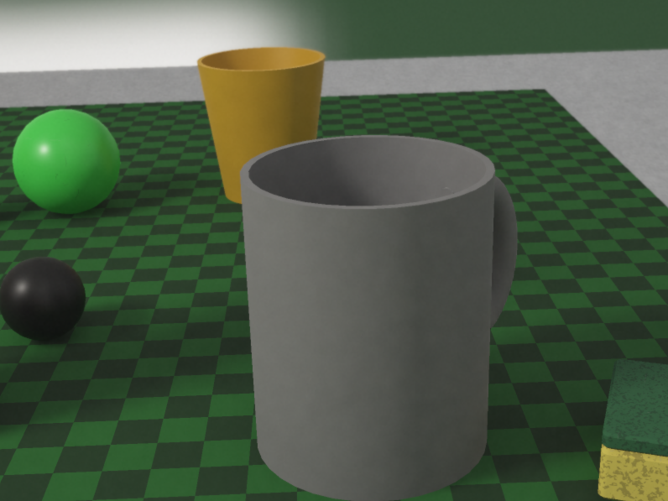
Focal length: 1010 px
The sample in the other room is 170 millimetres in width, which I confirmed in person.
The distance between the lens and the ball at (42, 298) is 462 millimetres.
